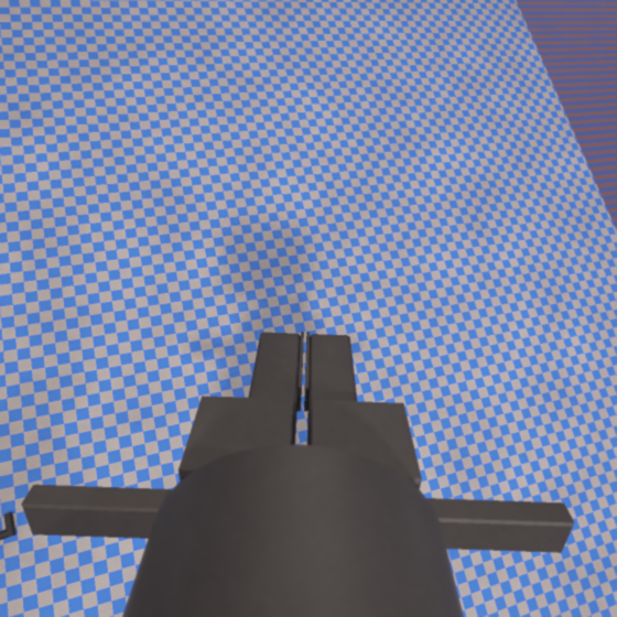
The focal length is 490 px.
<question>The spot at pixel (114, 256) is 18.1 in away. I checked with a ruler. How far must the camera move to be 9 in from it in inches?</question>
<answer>Going by the figure you gave, it's 9.1 in.</answer>
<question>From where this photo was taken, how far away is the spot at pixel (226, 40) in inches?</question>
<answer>That's 22.2 in.</answer>
